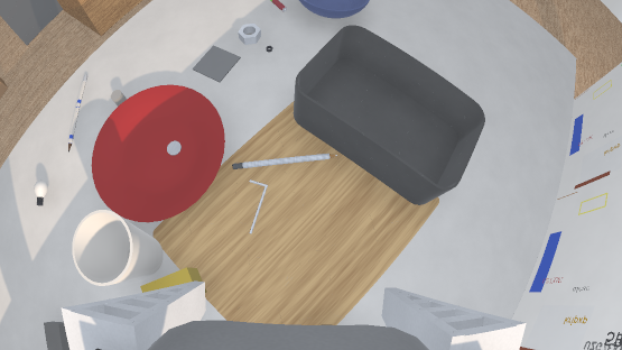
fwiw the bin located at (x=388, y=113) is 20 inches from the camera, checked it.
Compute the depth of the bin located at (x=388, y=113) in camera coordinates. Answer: 20 inches
